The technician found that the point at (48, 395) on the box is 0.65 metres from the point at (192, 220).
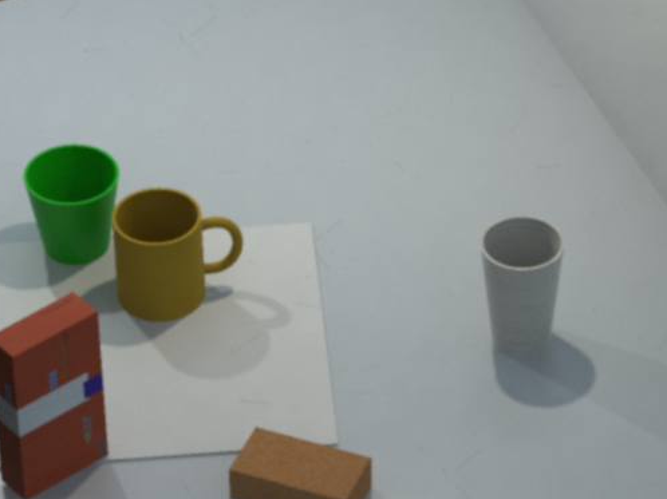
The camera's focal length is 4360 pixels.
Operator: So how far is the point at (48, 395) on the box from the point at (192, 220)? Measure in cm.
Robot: 65 cm
